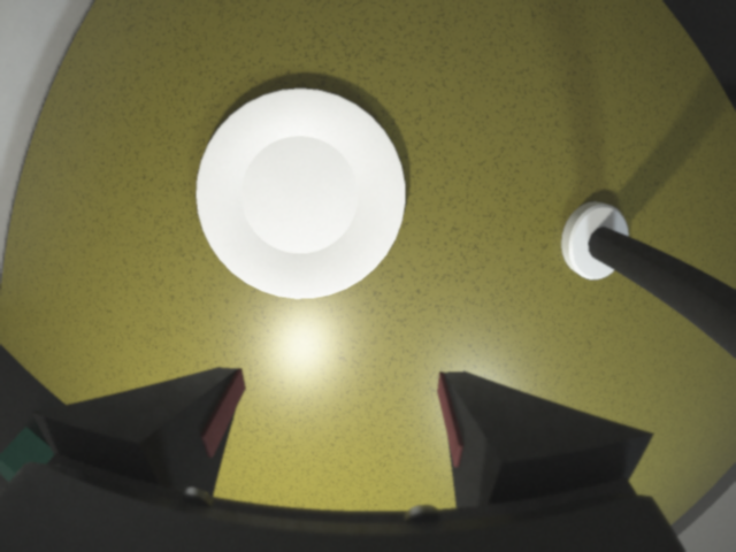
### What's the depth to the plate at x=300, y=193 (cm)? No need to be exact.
Approximately 36 cm.

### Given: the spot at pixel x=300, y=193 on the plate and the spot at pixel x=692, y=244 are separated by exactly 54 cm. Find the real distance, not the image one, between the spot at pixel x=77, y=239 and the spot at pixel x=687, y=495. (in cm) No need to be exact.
It comes to 145 cm.

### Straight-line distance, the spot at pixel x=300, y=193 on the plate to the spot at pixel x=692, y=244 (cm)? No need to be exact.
54 cm

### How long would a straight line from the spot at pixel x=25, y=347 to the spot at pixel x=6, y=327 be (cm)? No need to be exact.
6 cm

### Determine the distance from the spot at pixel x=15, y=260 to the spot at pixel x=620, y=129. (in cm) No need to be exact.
I get 86 cm.

